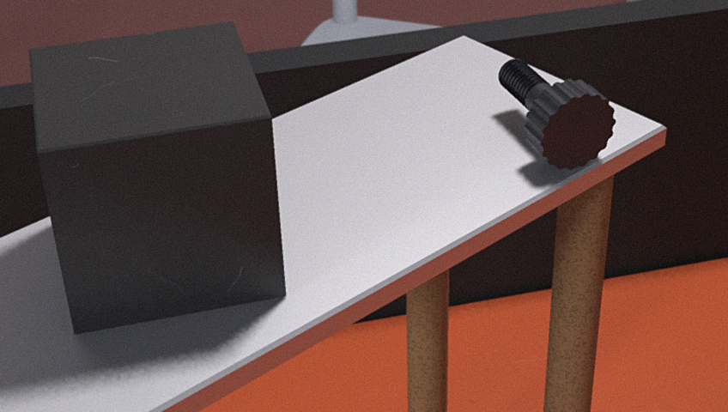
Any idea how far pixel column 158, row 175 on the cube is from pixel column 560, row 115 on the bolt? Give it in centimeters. Close to 11.9 cm.
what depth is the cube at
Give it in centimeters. I'd say 27.9 cm.
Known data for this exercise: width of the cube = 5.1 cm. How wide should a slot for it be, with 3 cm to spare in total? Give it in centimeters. That comes to 8.1 cm.
